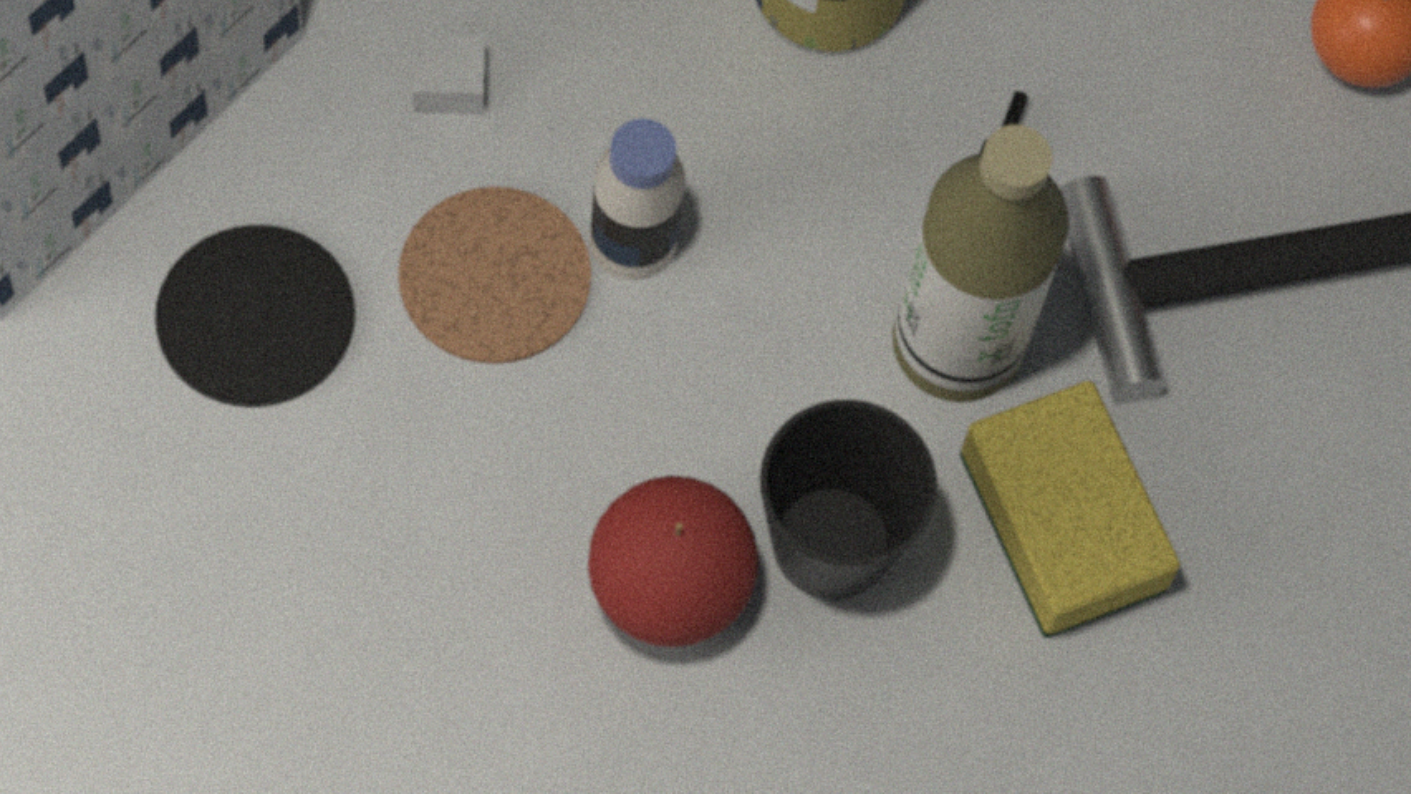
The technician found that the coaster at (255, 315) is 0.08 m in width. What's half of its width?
0.04 m.

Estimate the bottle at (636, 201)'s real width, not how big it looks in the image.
0.04 m.

